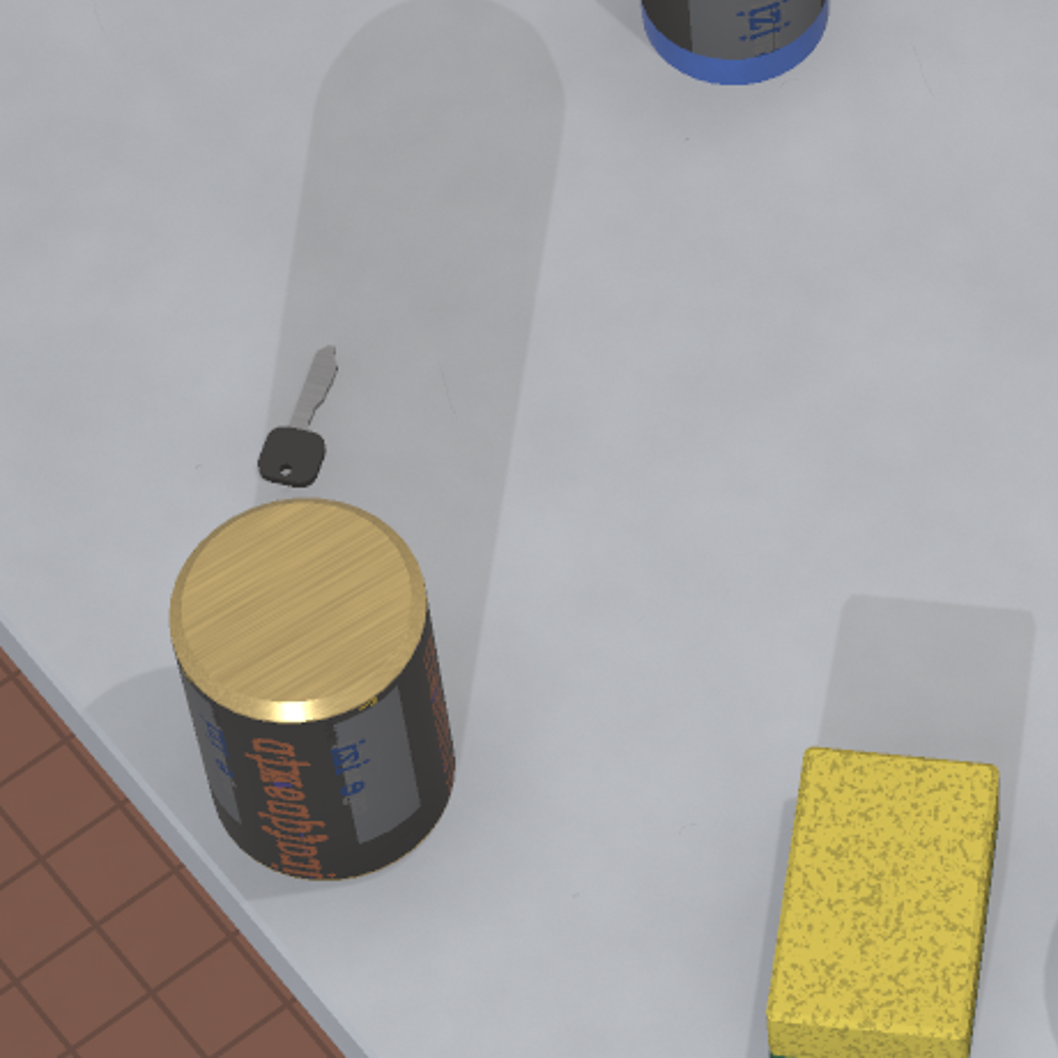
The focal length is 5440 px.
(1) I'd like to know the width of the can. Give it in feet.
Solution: Approx. 0.2 feet
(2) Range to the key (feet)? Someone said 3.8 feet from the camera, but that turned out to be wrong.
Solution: Approx. 5.6 feet
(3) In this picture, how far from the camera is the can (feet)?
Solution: Approx. 5.1 feet
